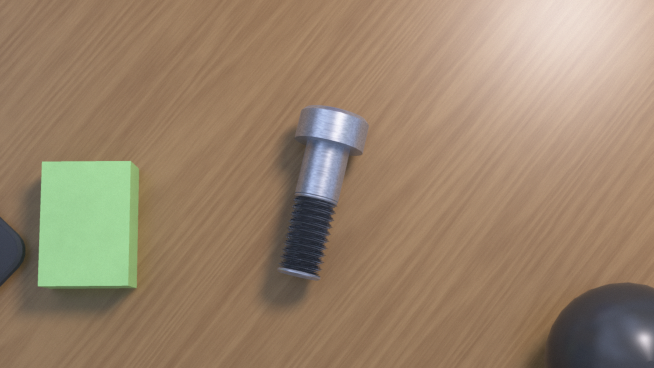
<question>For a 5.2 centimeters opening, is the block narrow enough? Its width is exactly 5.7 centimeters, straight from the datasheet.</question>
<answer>No</answer>
